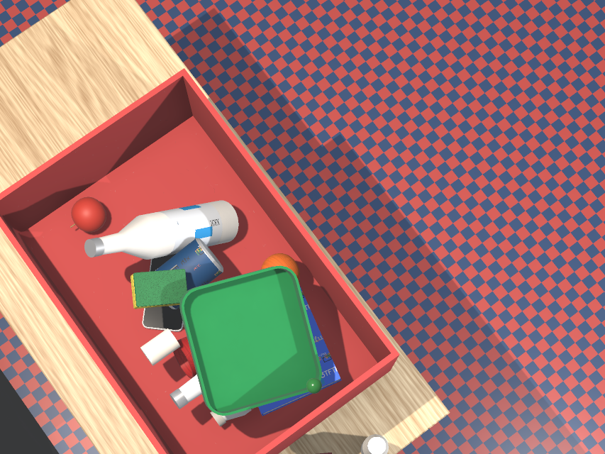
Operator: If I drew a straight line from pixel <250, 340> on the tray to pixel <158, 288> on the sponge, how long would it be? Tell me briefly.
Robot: Around 17 cm.
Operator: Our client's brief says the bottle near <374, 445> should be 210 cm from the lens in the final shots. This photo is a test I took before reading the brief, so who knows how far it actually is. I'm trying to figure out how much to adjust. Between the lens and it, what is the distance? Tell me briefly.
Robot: 216 cm, roughly.
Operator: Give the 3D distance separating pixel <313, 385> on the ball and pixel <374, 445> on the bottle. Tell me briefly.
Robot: Approximately 15 cm.
